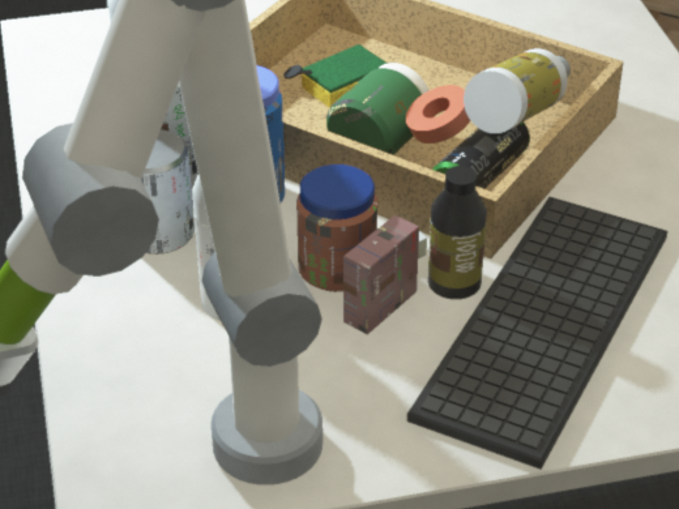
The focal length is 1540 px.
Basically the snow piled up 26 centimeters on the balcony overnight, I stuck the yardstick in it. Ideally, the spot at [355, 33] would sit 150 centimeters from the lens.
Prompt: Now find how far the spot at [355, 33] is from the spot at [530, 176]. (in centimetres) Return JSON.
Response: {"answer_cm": 41}

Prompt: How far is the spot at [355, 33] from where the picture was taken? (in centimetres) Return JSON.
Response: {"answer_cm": 190}

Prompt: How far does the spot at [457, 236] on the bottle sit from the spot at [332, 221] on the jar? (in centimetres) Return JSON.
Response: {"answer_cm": 12}

